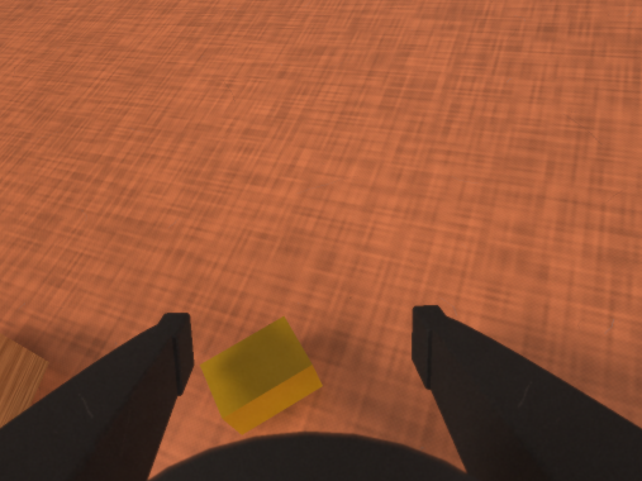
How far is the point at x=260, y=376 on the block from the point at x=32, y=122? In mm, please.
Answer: 249 mm
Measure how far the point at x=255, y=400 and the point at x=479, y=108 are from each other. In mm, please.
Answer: 177 mm
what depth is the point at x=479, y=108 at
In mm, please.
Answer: 246 mm
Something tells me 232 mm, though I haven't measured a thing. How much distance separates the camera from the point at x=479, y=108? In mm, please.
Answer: 246 mm
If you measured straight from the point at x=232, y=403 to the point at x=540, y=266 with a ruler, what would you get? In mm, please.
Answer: 126 mm
